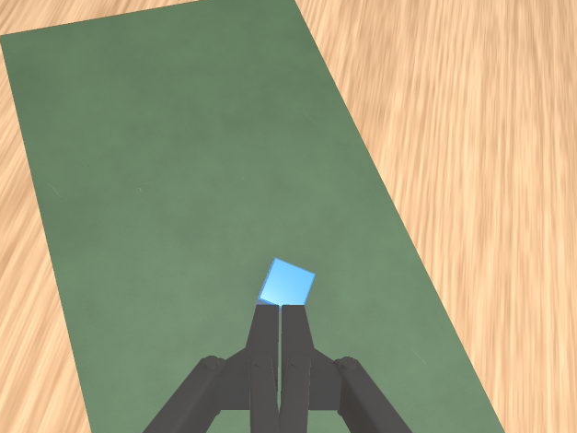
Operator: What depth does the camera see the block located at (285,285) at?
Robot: 9.7 in
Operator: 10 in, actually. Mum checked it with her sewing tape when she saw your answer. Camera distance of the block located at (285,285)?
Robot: 10 in
